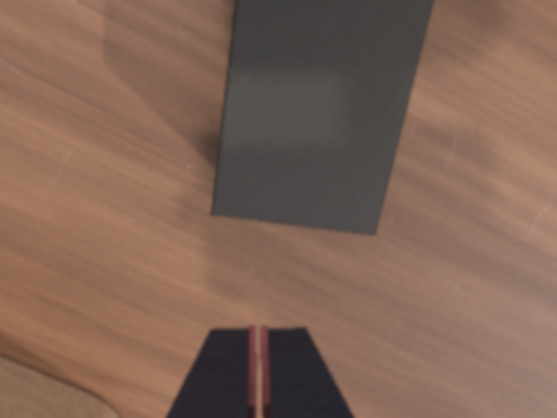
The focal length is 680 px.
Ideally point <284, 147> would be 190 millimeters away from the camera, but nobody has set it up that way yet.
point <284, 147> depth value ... 171 millimeters
